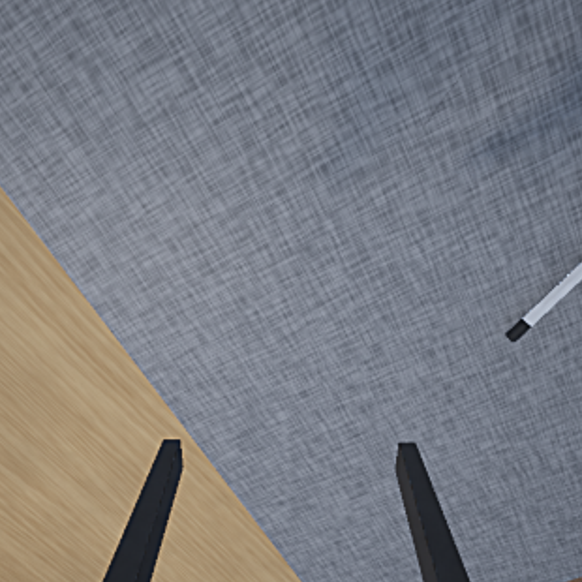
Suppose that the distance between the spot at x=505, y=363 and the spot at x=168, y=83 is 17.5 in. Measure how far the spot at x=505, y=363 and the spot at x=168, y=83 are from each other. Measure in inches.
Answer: 17.5 in.
